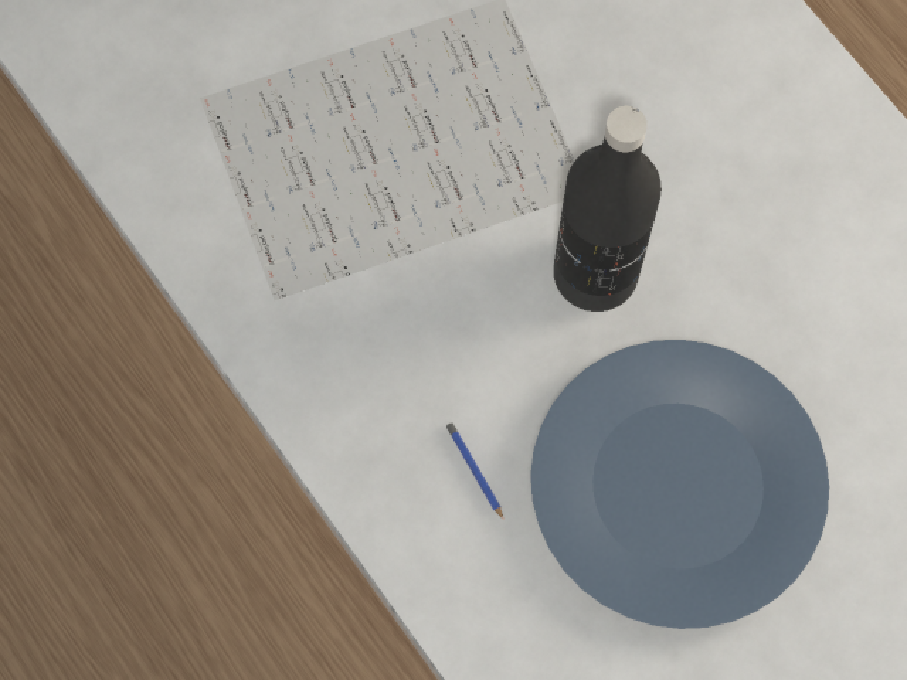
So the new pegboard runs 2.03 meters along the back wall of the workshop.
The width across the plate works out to 0.25 meters.
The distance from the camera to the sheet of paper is 1.78 meters.
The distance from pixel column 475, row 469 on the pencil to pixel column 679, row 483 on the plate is 0.17 meters.
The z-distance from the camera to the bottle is 1.54 meters.
